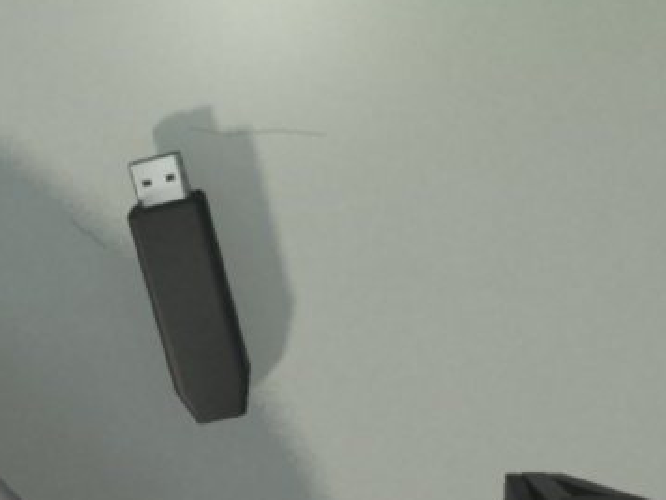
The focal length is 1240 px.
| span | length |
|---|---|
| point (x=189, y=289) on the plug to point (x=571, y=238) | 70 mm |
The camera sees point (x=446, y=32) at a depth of 220 mm.
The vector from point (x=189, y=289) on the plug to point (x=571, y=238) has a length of 70 mm.
